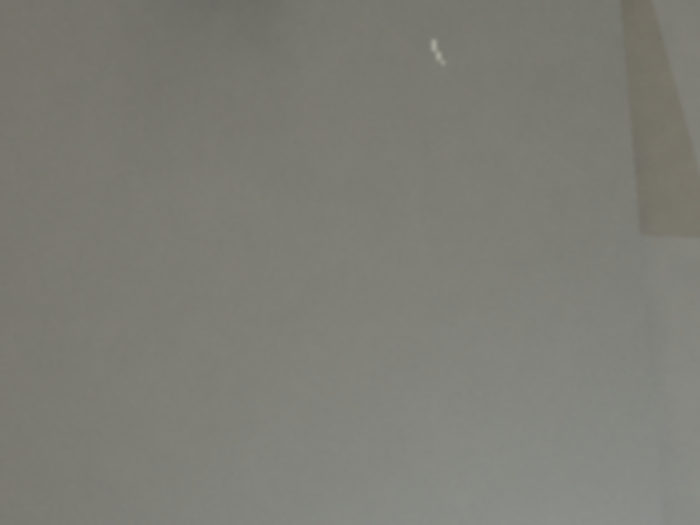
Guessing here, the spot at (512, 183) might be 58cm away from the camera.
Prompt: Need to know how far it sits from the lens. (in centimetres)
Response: 20.3

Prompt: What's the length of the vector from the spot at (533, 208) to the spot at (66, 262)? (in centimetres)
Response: 7

